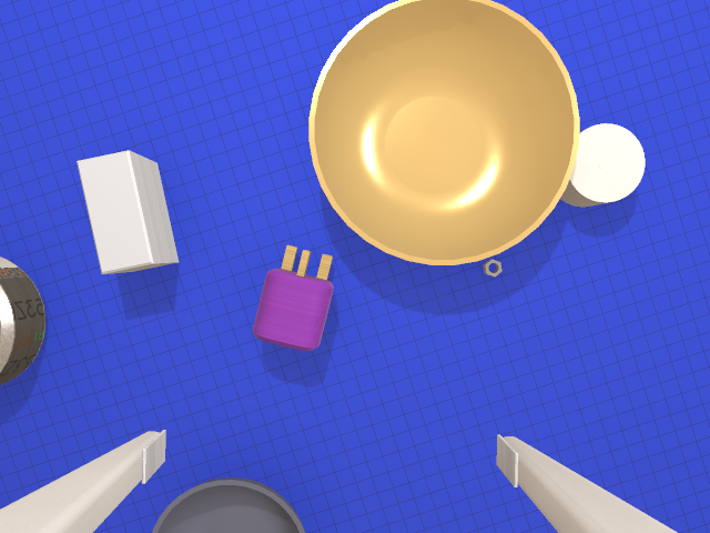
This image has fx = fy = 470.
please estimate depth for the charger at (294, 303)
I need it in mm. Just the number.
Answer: 256
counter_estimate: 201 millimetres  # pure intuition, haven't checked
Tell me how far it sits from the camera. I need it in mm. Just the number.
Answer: 256
